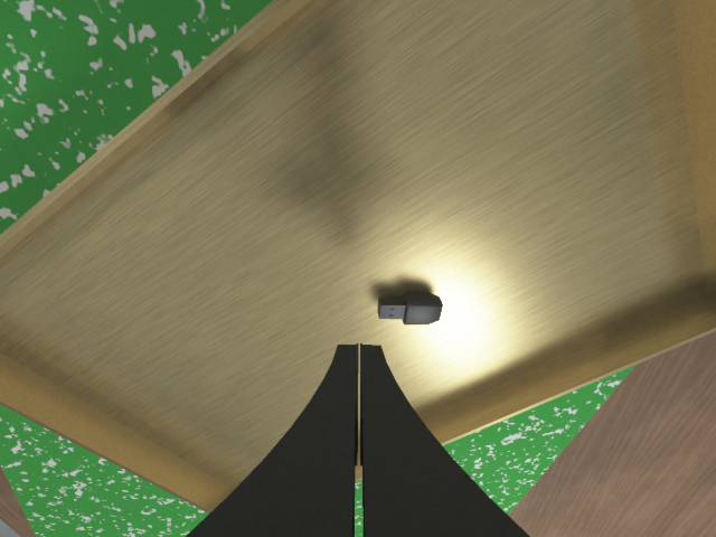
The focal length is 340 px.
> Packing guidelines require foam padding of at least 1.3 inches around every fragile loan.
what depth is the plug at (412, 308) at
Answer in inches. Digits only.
6.2
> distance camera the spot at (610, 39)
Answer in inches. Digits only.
4.6
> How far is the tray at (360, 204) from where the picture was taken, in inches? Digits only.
5.6
